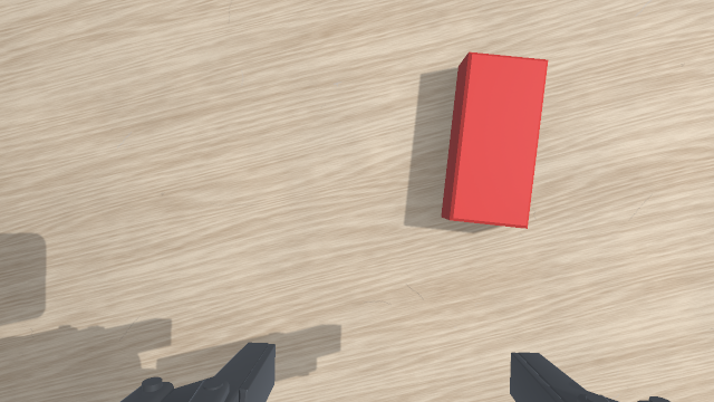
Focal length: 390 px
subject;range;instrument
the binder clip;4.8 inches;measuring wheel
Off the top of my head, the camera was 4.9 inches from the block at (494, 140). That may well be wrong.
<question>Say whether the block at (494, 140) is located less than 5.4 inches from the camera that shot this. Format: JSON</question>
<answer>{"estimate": false}</answer>
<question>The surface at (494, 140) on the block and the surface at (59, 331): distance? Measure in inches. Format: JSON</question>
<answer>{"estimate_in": 9.9}</answer>
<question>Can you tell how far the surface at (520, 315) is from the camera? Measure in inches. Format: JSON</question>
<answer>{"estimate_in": 8.1}</answer>
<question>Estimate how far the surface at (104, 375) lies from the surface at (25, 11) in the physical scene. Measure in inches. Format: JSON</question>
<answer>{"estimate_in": 8}</answer>
